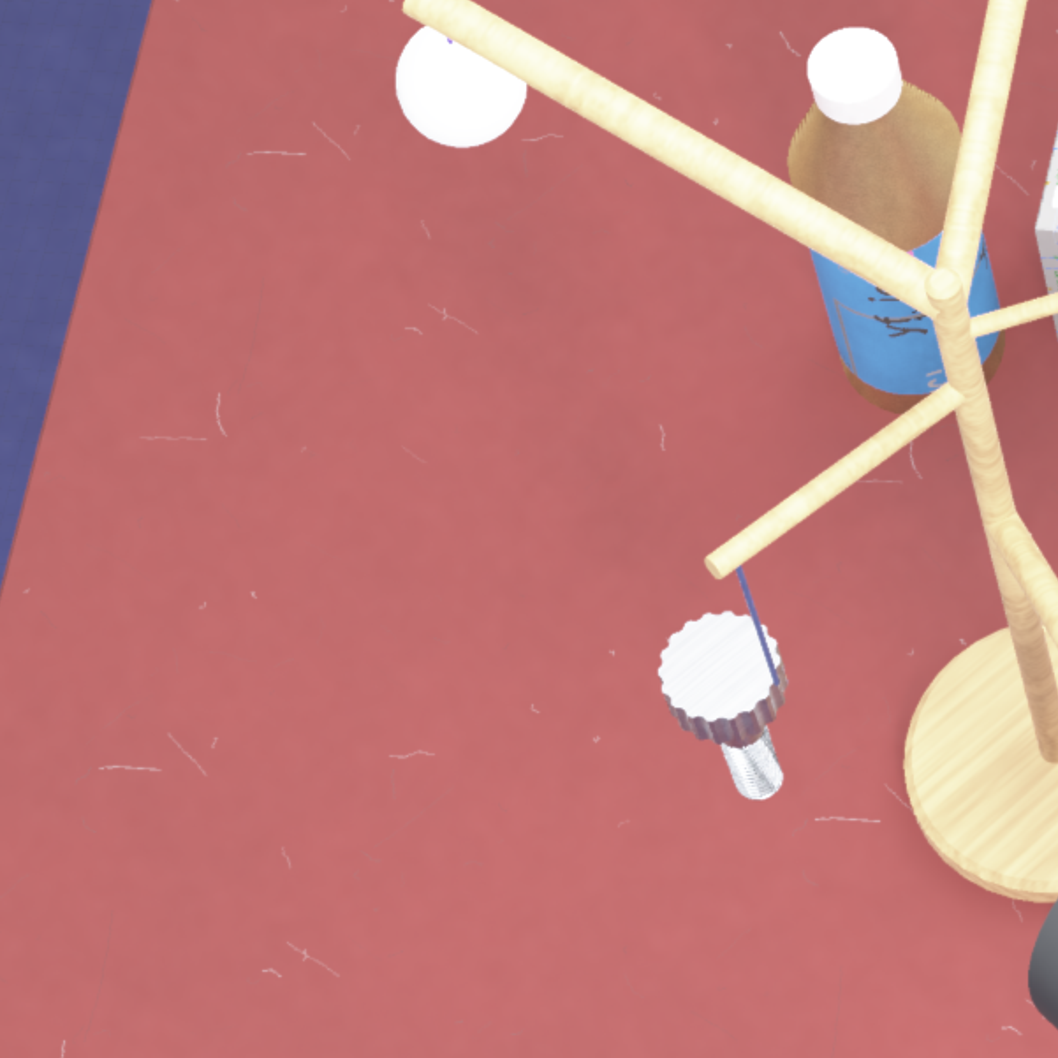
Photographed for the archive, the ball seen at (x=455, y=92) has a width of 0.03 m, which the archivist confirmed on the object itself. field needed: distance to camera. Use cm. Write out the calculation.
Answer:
Physical size: about 3.0 cm, as given
Edges: (399, 65), (507, 127)
Size in the image = sqrt((507 - 399)^2 + (127 - 65)^2) = 125 px
Focal length: about 5410 px
Distance = focal length * physical size / size in the image = 5410 * 3.0 / 125 = 129.8 cm
